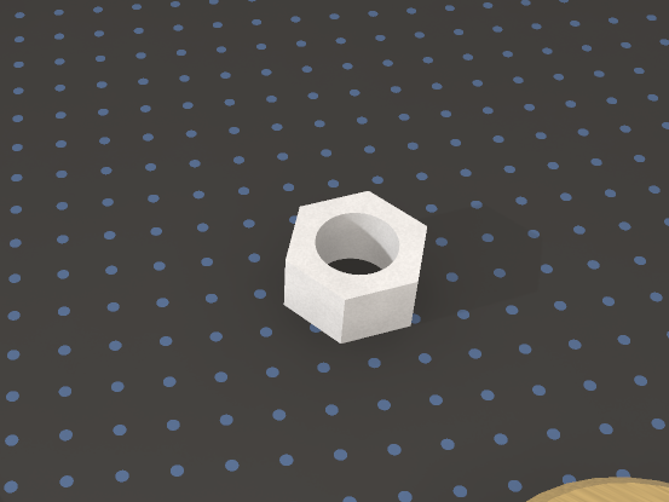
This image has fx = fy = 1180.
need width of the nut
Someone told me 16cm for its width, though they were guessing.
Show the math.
Depth ≈ 33.9 cm
Edges: (287, 256), (417, 277)
Size in the image = √((417 − 287)² + (277 − 256)²) = 132 px
True size = depth × size in the image ÷ focal length = 33.9 × 132 ÷ 1180 = 3.8 cm
